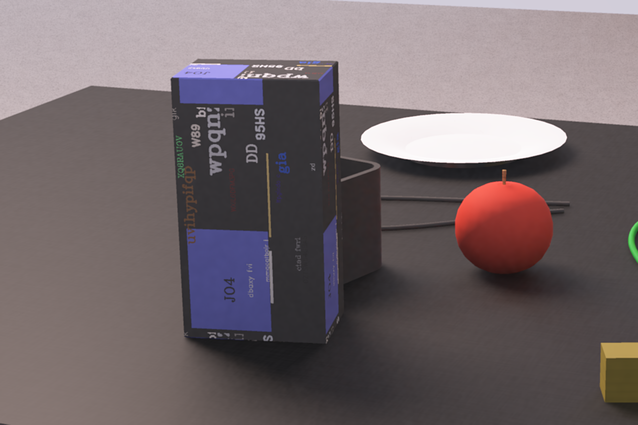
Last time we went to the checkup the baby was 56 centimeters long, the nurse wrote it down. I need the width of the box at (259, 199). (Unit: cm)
Roughly 10.6 centimeters
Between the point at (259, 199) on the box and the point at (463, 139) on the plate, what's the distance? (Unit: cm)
Roughly 53.1 centimeters
